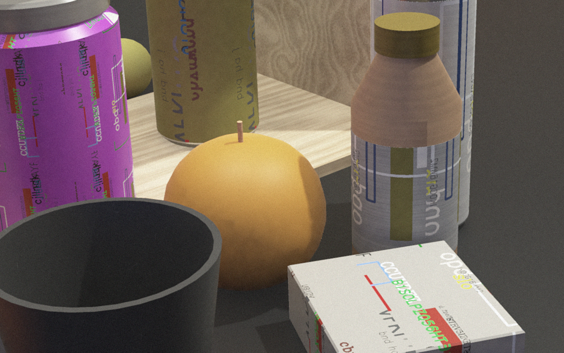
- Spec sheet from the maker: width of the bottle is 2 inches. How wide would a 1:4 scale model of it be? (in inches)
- That comes to 0.5 inches.
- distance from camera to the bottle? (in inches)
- That's 19.6 inches.
